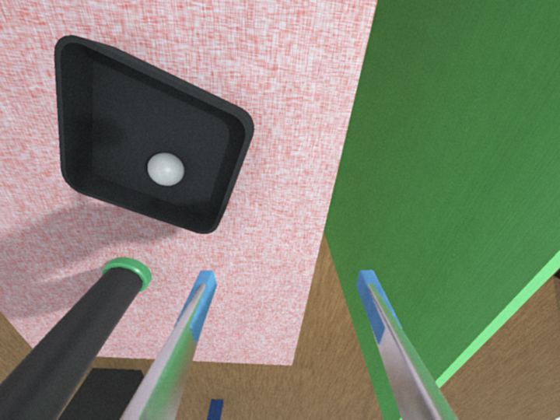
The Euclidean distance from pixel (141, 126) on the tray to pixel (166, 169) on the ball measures 7.9 centimeters.
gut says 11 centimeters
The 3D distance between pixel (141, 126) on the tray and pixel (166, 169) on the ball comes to 7.9 centimeters.
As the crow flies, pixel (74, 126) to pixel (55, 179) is 13.7 centimeters.
